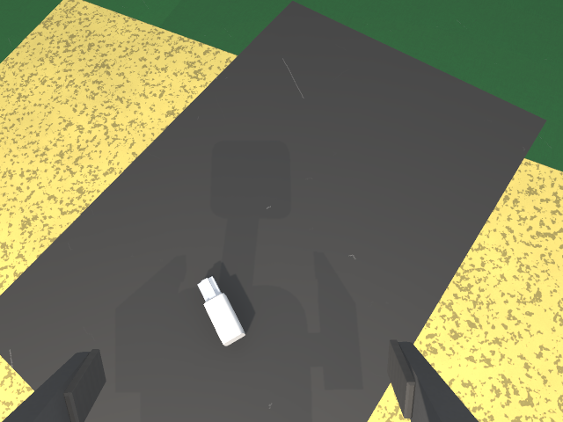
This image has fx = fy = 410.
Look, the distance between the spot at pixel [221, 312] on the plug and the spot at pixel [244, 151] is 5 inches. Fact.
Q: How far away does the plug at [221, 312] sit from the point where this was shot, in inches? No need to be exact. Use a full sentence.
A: The plug at [221, 312] has a depth from the camera of 10 inches.
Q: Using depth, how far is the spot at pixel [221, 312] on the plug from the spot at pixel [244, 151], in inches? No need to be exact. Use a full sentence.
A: The Euclidean distance from the spot at pixel [221, 312] on the plug to the spot at pixel [244, 151] measures 5 inches.
